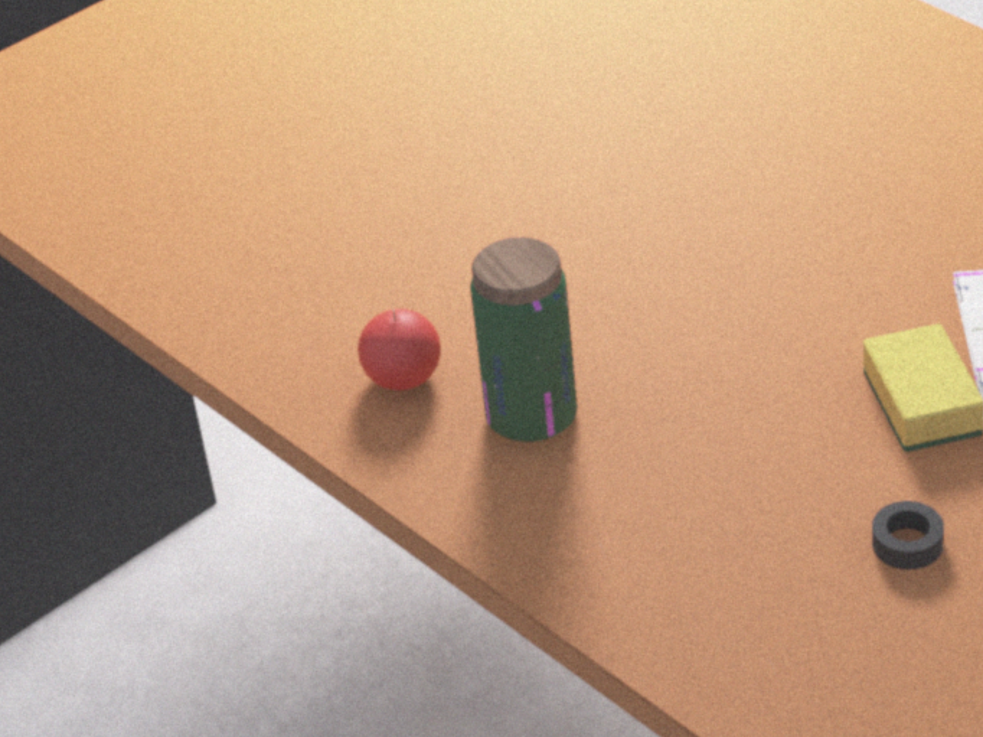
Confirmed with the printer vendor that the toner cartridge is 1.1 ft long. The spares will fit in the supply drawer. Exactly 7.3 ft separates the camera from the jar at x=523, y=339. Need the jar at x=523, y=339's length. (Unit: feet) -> around 0.7 ft
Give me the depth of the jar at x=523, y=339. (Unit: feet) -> 7.3 ft
